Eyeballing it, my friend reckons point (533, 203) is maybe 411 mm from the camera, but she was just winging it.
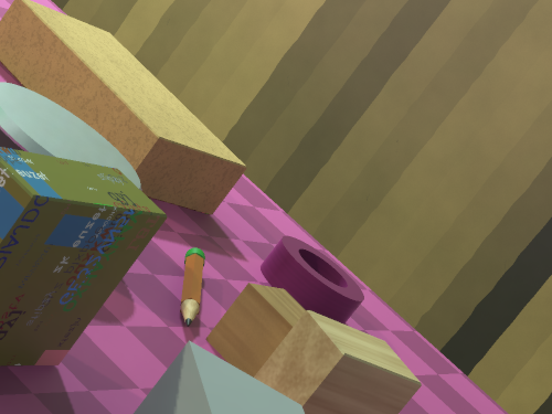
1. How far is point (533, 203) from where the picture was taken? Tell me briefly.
1244 mm from the camera.
